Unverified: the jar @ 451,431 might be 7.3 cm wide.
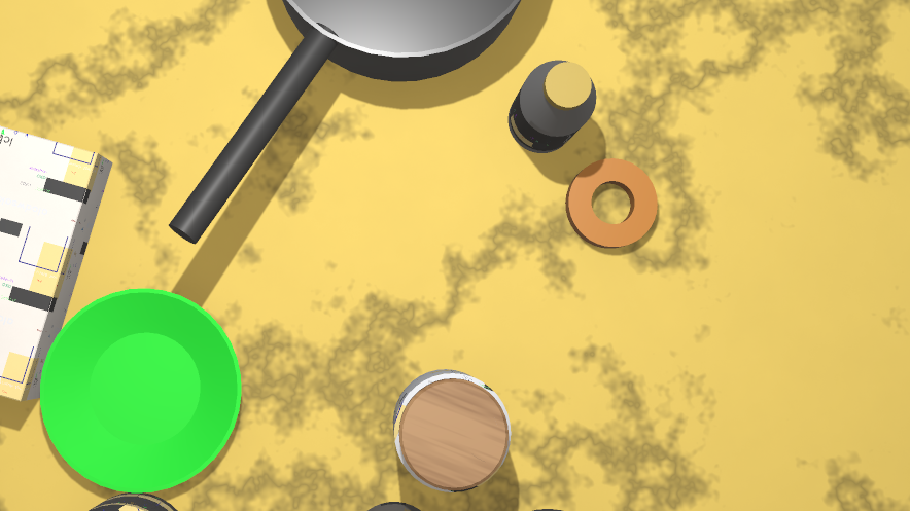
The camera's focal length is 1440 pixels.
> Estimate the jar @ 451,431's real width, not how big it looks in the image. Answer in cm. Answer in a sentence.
I'd estimate 7.5 centimetres.
